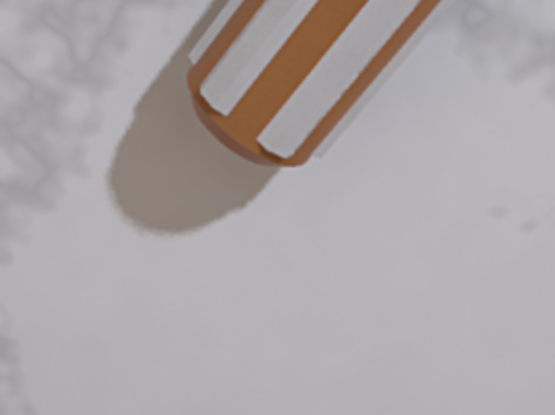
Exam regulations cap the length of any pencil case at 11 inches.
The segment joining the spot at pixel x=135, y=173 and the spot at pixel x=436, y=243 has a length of 2.1 inches.
